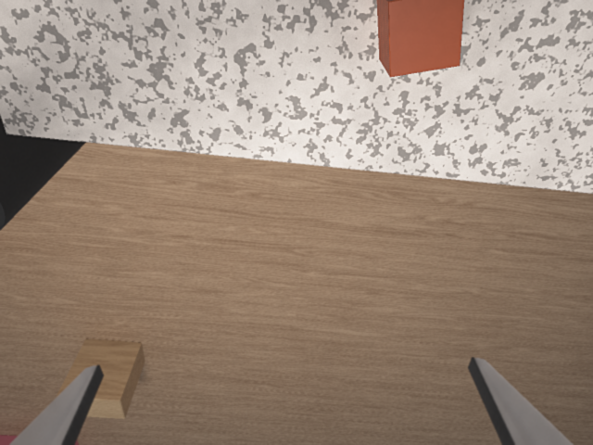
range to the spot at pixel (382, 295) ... 183 centimeters
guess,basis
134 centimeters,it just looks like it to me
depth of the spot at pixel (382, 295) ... 183 centimeters
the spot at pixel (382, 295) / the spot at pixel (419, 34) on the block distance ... 164 centimeters
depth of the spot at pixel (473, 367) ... 11 centimeters
